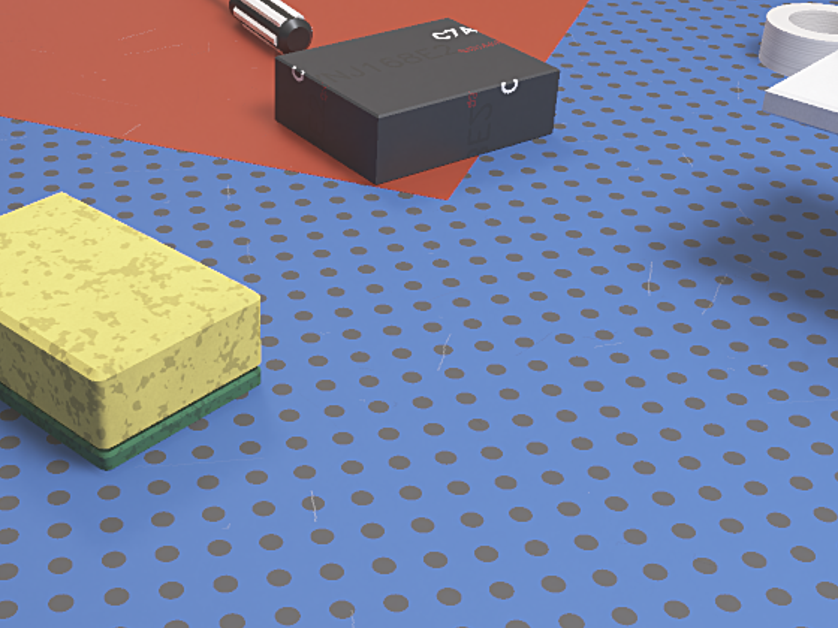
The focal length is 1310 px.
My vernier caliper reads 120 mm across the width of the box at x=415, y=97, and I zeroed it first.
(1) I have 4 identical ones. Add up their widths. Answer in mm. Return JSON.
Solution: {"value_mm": 480}
